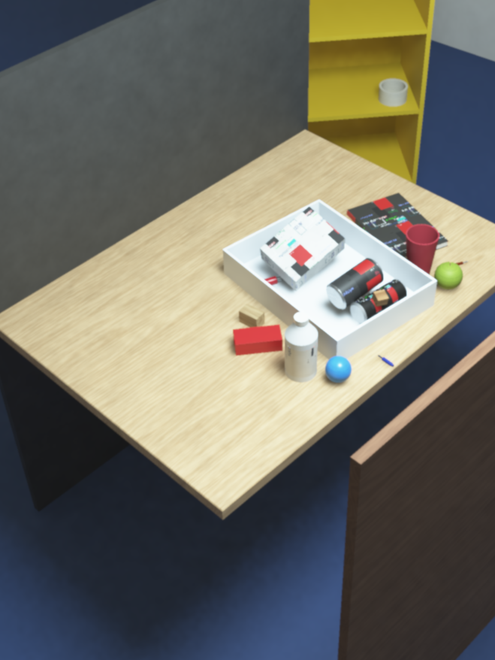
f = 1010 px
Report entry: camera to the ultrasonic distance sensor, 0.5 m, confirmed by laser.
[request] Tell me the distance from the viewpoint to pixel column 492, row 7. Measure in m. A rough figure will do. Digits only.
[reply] 4.4
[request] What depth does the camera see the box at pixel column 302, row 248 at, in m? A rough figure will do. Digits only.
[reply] 2.3
